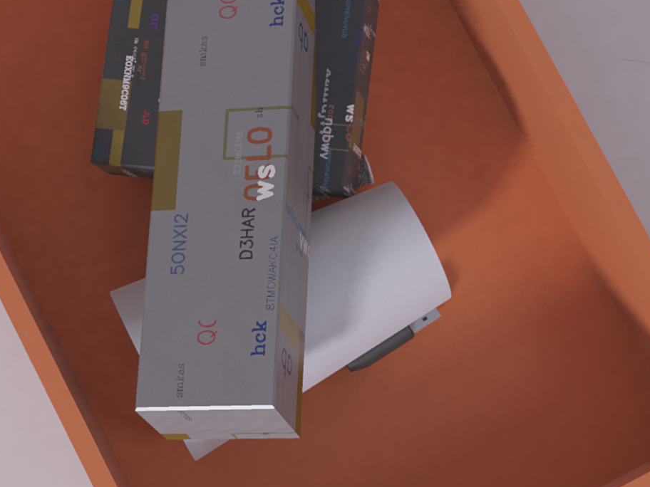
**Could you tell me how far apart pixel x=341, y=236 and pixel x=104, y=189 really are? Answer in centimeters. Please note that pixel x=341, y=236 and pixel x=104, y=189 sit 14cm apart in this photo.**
14

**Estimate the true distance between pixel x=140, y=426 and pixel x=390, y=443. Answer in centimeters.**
12

